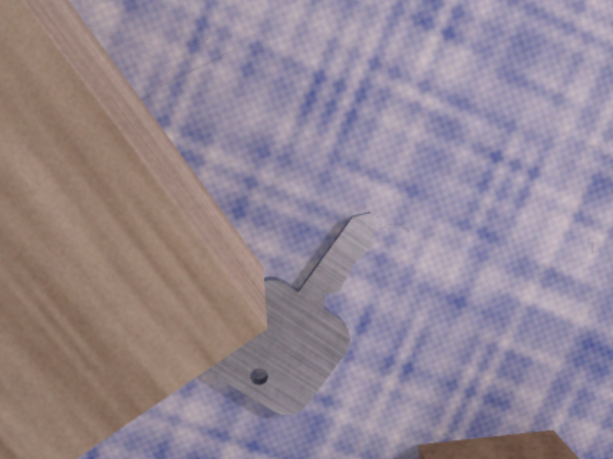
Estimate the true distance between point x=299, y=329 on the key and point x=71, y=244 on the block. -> 2.4 in
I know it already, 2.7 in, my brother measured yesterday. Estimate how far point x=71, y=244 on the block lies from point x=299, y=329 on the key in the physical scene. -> 2.7 in
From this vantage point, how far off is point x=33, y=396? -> 4.9 in
